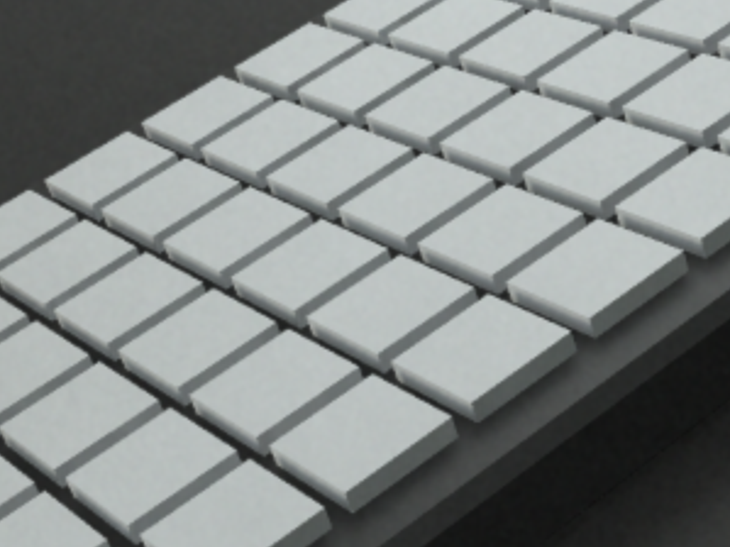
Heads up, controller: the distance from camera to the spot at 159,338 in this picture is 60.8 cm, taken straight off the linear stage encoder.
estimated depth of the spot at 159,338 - 60.8 cm.
